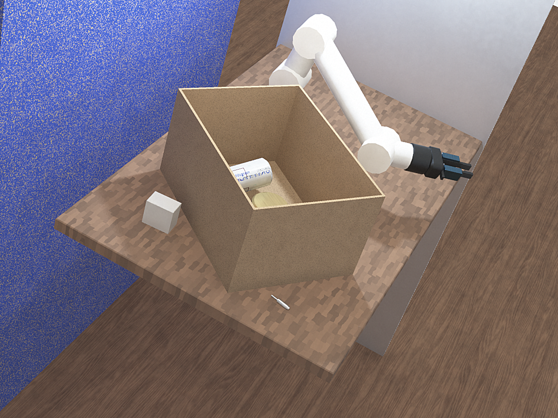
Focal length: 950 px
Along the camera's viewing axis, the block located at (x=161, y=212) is 1.96 m out.
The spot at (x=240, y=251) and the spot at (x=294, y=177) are 0.43 m apart.
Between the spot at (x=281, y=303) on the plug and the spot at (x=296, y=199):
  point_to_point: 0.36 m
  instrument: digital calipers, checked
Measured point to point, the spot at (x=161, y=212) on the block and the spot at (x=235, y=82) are 0.68 m apart.
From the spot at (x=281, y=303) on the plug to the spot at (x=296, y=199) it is 0.36 m.
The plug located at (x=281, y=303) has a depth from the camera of 1.9 m.
